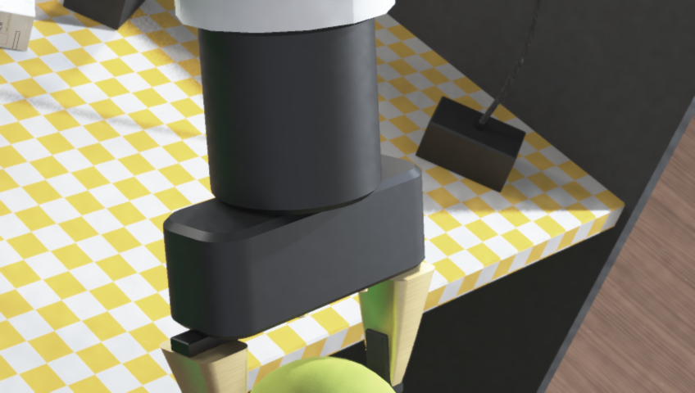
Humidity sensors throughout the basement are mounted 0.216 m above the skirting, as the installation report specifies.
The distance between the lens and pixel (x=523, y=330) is 1.638 m.
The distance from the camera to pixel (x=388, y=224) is 0.637 m.
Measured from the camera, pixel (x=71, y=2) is 1.467 m away.
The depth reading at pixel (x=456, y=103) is 1.478 m.
